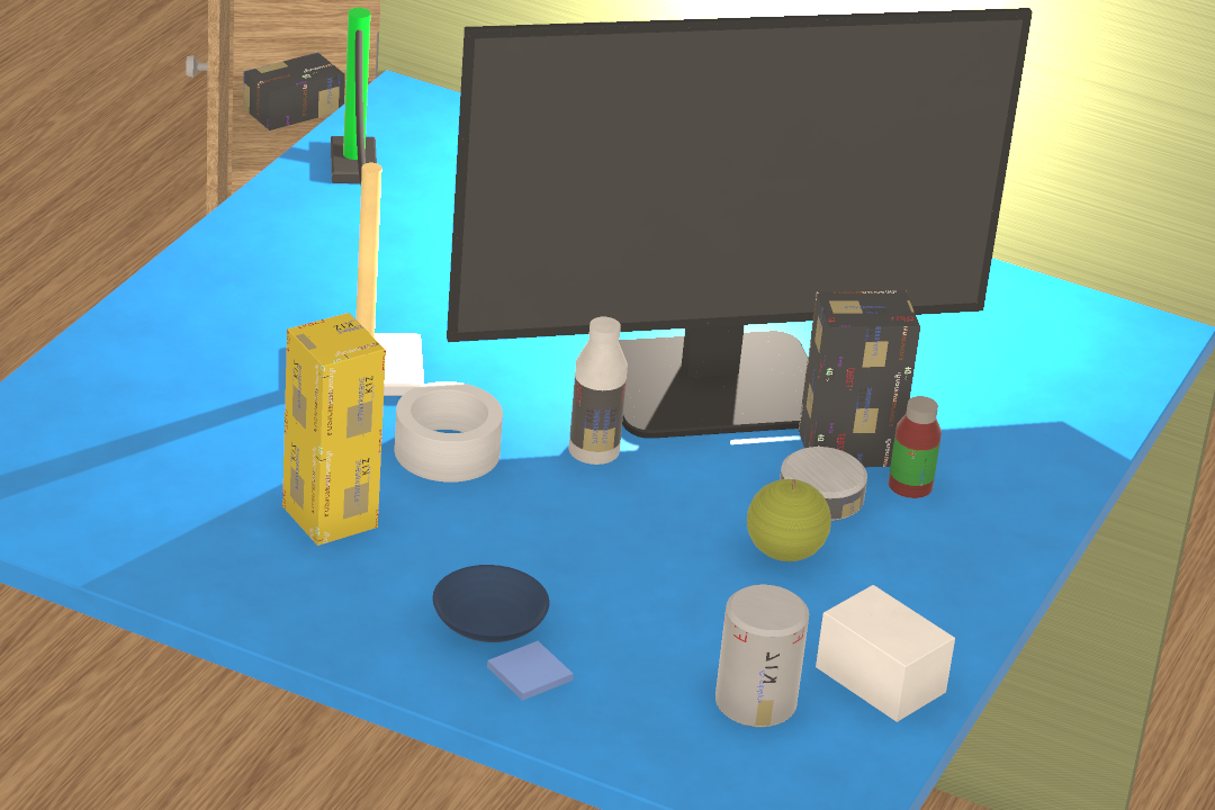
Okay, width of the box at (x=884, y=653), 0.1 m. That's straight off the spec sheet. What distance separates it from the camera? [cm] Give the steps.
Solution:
Physical size ≈ 10.0 cm (from the question)
Edge pixels: (856, 694), (912, 611)
Size in pixels = √((912 - 856)² + (694 - 611)²) = 100 px
Focal length ≈ 3310 px
Depth = focal length × physical size / size in pixels = 3310 × 10.0 / 100 = 331.0 cm
